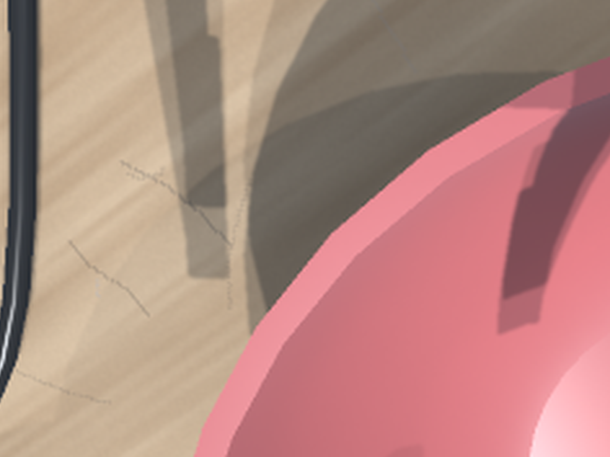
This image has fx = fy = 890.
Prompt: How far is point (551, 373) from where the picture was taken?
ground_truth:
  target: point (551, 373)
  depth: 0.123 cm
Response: I think there's been a mix-up: it looks like 0.123 m, not 0.123 cm.

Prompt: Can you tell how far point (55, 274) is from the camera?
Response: 0.136 m

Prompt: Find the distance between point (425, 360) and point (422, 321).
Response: 0.007 m

